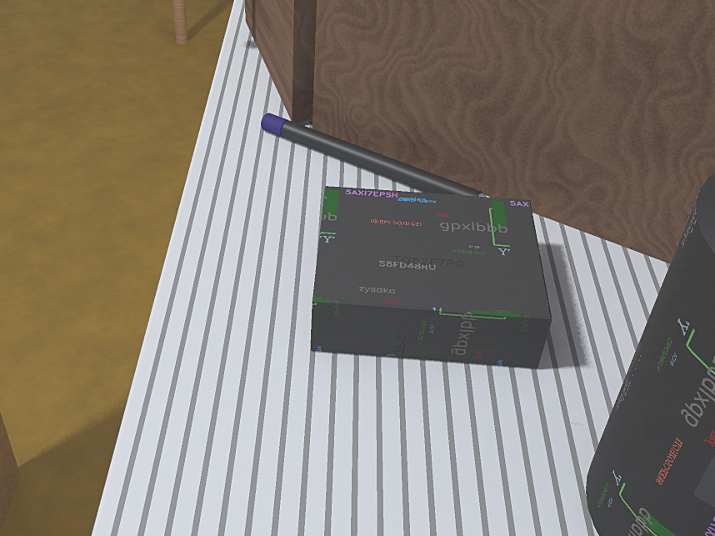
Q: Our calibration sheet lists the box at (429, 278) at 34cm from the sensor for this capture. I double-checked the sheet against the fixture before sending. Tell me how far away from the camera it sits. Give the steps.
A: Distance ≈ 34.0 cm (from the question)
So the depth is 34.0 cm.
